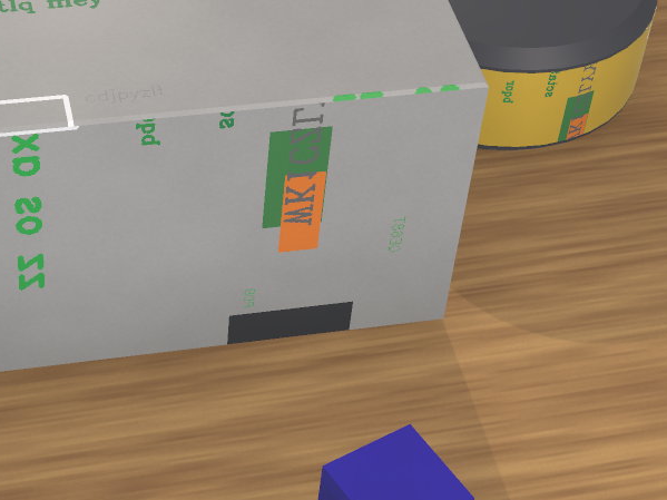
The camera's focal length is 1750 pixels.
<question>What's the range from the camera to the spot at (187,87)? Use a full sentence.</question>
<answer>The spot at (187,87) sits 36.5 centimeters from the camera.</answer>
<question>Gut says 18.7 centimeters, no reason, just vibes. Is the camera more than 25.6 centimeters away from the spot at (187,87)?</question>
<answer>yes</answer>
